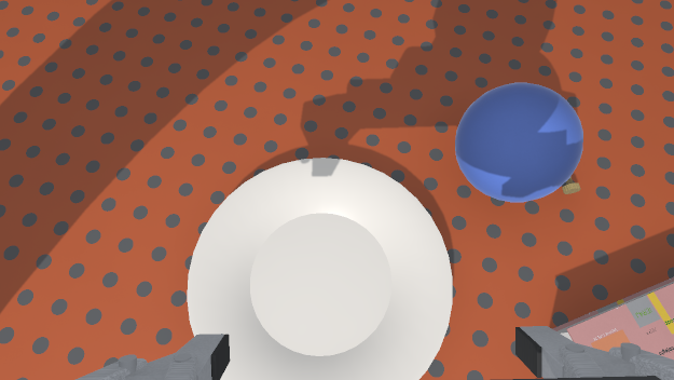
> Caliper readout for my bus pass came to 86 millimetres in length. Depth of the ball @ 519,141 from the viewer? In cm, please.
Its depth is about 21.4 centimeters.
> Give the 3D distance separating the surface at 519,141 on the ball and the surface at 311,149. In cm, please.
Approximately 12.6 centimeters.
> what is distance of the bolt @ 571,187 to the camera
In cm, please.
Its depth is about 26.2 centimeters.
